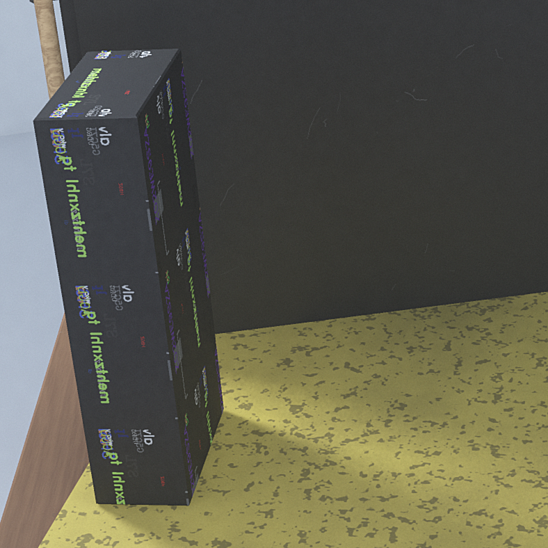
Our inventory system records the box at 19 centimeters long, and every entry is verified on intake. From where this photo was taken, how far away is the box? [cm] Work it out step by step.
True size: about 19.0 cm, as given
Opposite edges: (103, 52), (157, 504)
Size in pixels = sqrt((157 - 103)^2 + (504 - 52)^2) = 455 px
Focal length: about 1620 px
Depth = focal length * true size / size in pixels = 1620 * 19.0 / 455 = 67.6 cm
